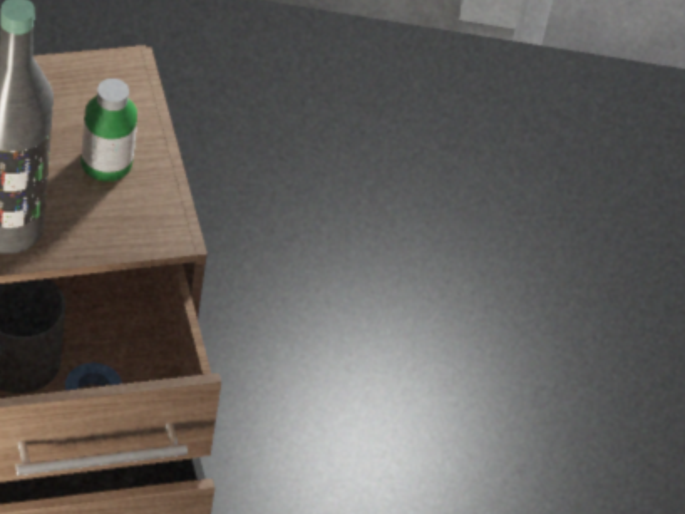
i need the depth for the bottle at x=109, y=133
Roughly 3.01 metres.
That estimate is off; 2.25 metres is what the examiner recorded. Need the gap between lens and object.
2.25 metres.
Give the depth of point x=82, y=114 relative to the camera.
Roughly 2.33 metres.
